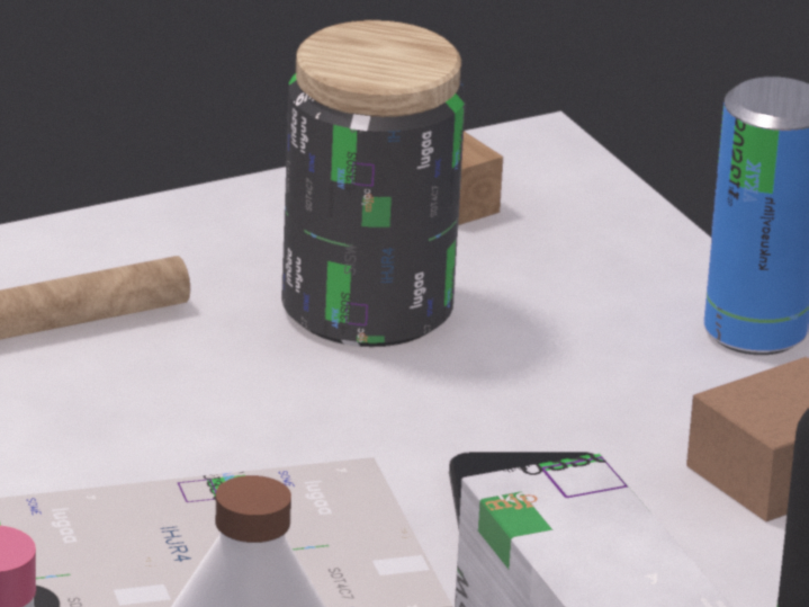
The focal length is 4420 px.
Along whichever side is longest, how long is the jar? Maybe 0.16 m.
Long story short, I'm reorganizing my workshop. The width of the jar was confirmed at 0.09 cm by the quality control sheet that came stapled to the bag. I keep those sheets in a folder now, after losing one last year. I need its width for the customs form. It looks closer to 0.09 m, so I'd double-check that 0.09 cm.
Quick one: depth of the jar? Its depth is about 2.18 m.
